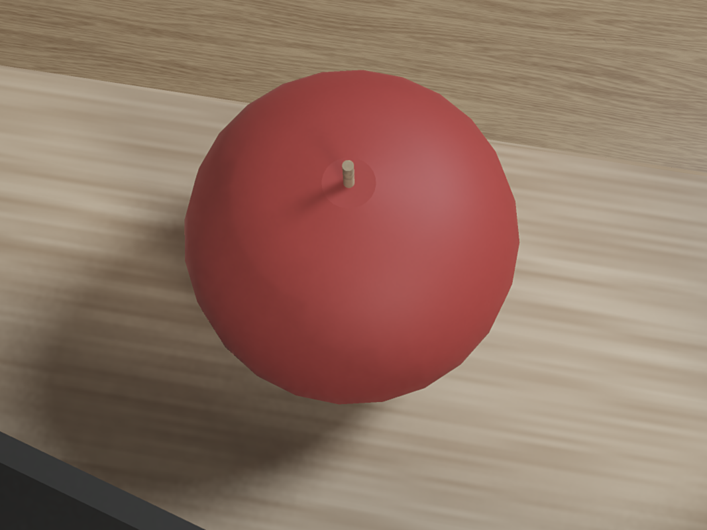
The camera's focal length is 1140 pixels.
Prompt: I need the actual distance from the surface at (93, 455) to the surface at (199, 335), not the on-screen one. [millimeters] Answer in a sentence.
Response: Taking depth into account, the surface at (93, 455) and the surface at (199, 335) are 44mm apart.

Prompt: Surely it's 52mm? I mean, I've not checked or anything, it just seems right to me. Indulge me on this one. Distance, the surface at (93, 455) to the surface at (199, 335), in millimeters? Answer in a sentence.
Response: A string stretched from the surface at (93, 455) to the surface at (199, 335) would measure 44mm.

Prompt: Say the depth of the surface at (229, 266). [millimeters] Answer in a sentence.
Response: The surface at (229, 266) sits 260mm from the camera.

